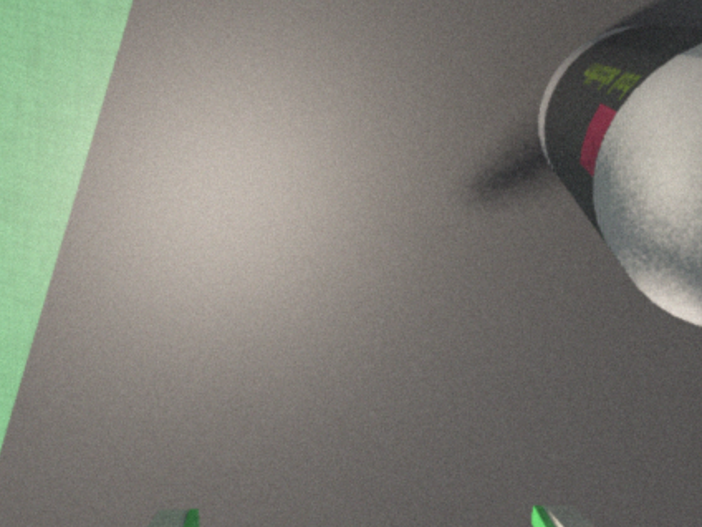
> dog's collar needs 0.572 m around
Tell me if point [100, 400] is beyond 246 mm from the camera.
Yep
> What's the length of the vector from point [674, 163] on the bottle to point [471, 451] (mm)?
206 mm
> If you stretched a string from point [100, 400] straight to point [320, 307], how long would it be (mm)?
127 mm
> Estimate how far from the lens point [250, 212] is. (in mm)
270 mm
